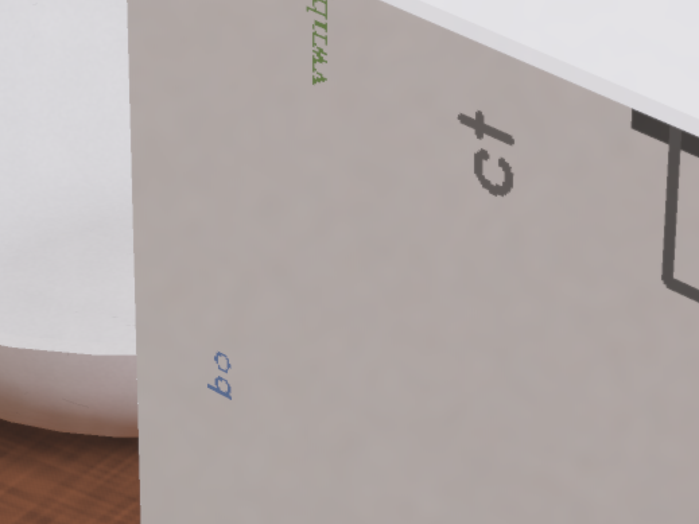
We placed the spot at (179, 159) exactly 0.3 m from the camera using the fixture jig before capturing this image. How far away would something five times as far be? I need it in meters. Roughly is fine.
Going by the figure you gave, it's 1.5 m.
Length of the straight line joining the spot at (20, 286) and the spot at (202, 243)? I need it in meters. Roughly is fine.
Straight line: 0.28 m.
